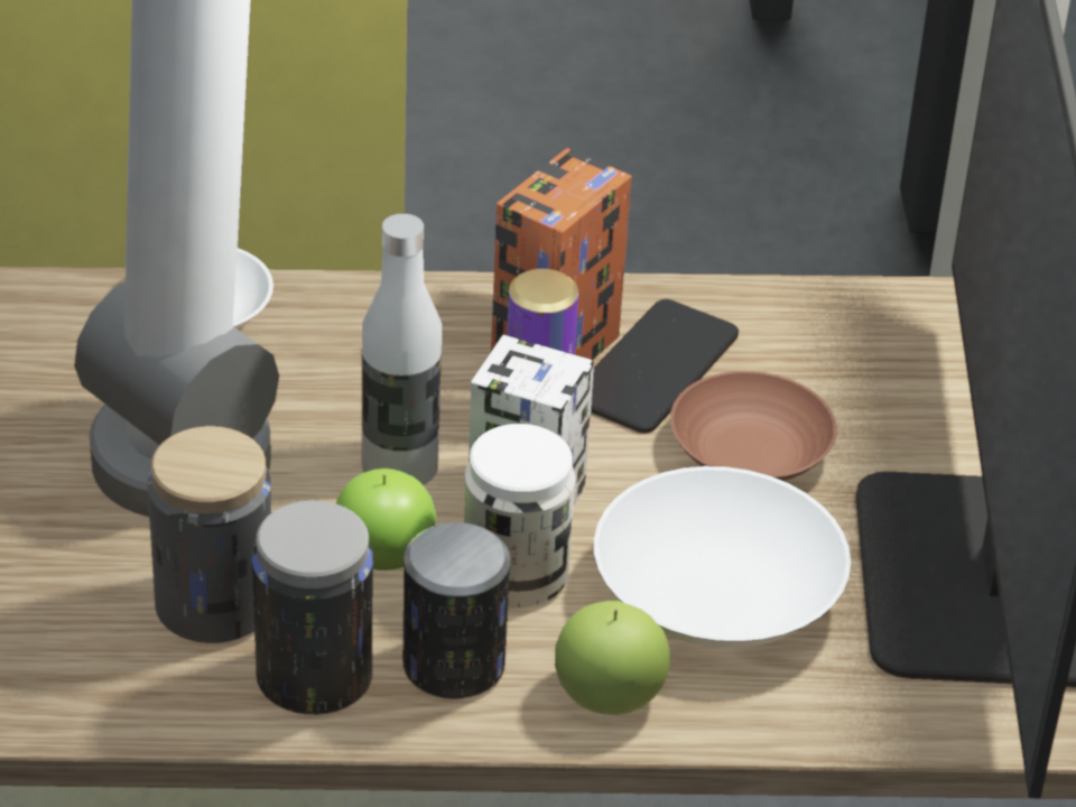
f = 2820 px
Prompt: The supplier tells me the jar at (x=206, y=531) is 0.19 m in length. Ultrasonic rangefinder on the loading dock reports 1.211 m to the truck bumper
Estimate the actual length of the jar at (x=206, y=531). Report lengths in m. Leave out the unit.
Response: 0.19

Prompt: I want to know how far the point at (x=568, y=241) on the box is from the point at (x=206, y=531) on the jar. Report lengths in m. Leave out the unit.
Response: 0.48

